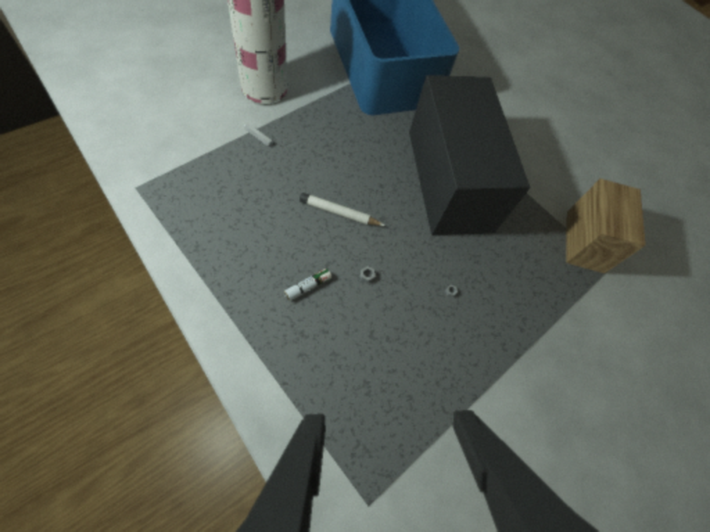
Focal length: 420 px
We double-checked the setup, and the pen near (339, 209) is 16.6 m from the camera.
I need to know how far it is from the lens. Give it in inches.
It looks closer to 16.6 inches, so I'd double-check that 16.6 m.
